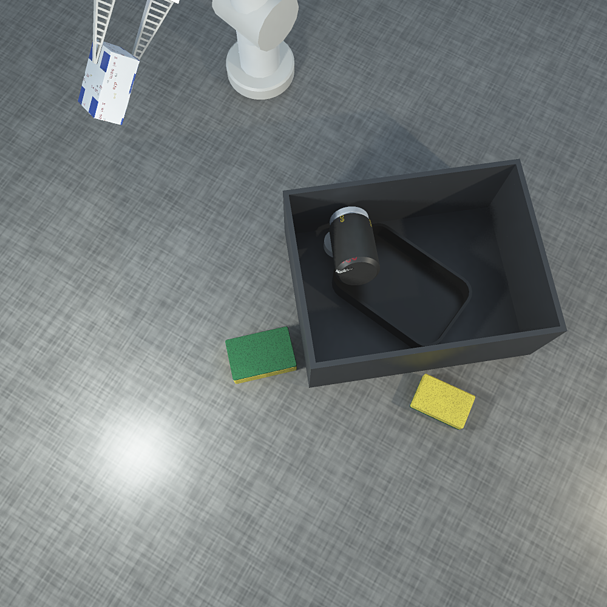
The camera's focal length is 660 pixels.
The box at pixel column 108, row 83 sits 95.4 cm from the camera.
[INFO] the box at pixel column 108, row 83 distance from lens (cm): 95.4
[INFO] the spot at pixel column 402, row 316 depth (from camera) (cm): 119.4
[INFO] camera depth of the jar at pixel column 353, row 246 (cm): 107
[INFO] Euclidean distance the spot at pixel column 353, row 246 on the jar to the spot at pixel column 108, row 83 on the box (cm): 44.2
